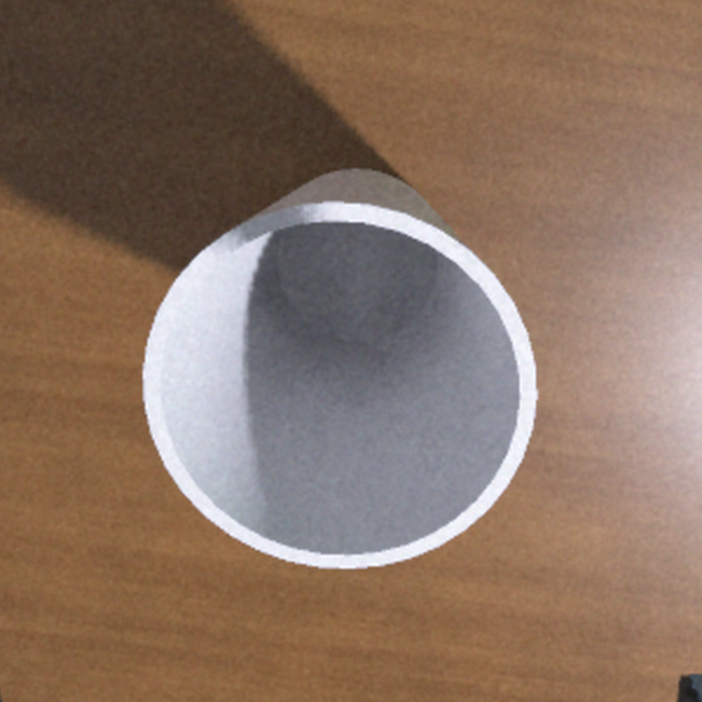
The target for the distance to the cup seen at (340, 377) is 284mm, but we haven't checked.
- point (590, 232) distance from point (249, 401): 110mm
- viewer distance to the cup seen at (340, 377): 254mm
